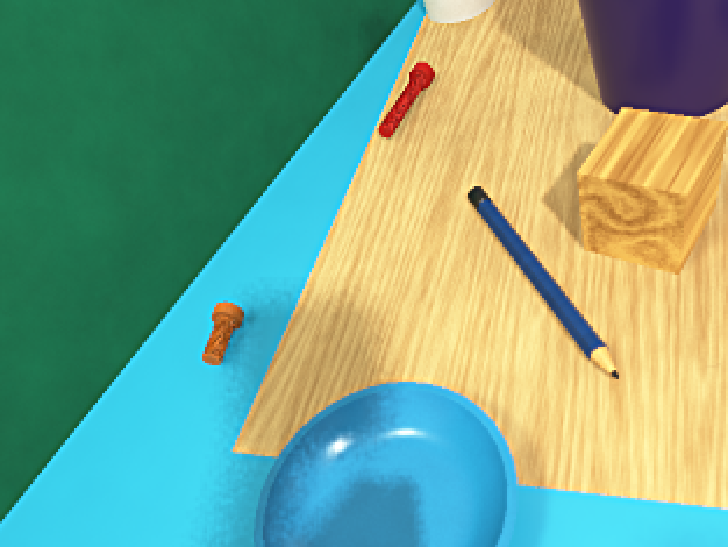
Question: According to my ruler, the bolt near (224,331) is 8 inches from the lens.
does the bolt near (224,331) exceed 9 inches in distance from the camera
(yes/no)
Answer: No

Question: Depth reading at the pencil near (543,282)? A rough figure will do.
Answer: 7 inches

